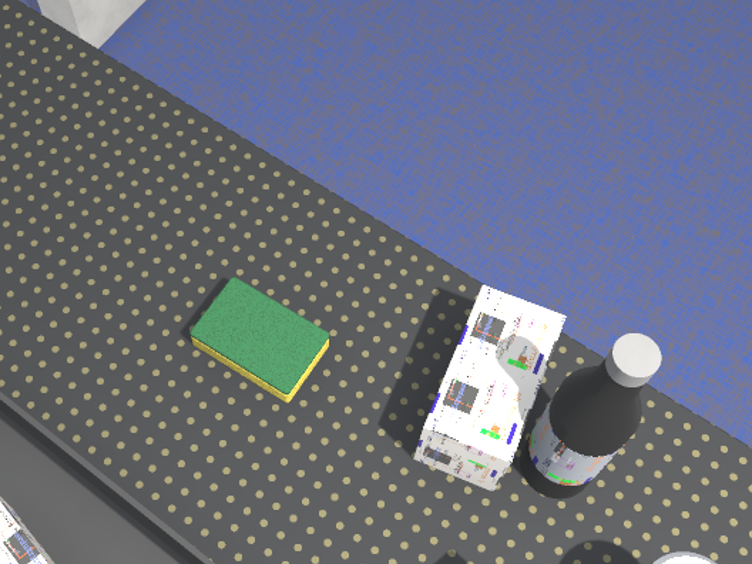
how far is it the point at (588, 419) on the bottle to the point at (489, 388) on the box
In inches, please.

Roughly 4.2 in.

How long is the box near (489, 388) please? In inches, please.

Roughly 5.9 in.

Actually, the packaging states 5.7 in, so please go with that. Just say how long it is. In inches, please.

5.7 in.

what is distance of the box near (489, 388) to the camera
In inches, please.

Roughly 30.3 in.

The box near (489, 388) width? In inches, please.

Roughly 2.6 in.

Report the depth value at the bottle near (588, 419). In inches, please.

Roughly 26.9 in.

